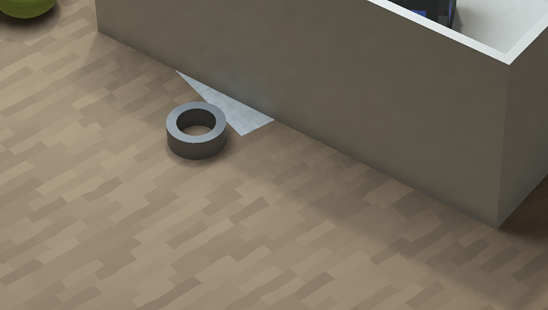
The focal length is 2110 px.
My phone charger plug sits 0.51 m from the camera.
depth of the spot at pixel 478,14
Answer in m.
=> 1.8 m
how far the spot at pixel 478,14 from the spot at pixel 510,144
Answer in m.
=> 0.26 m
